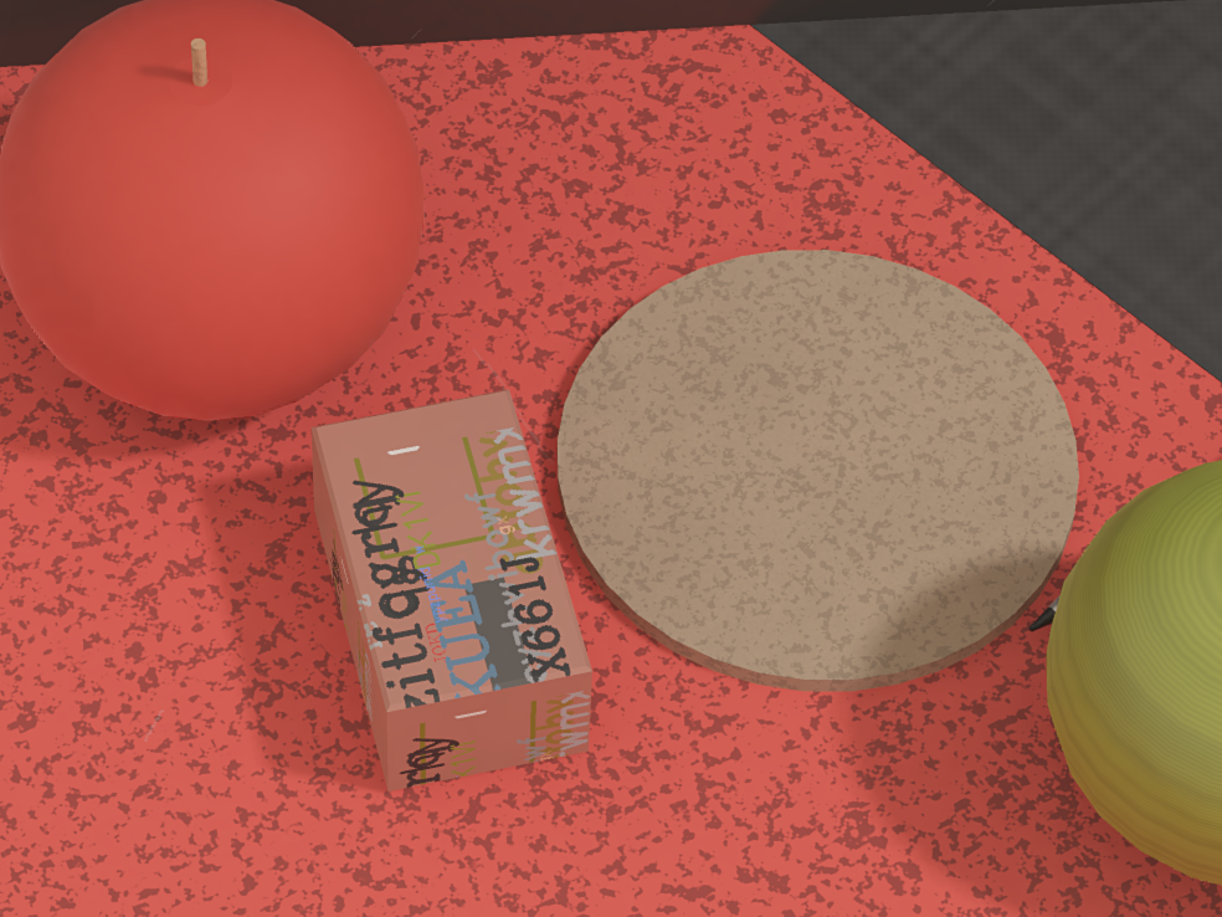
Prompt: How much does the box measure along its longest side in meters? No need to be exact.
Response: I make the box about 0.07 metres.

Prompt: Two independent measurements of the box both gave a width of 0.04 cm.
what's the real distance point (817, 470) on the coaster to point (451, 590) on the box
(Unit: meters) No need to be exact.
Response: About 0.08 metres.

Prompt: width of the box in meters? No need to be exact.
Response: It looks closer to 0.04 metres, so I'd double-check that 0.04 cm.

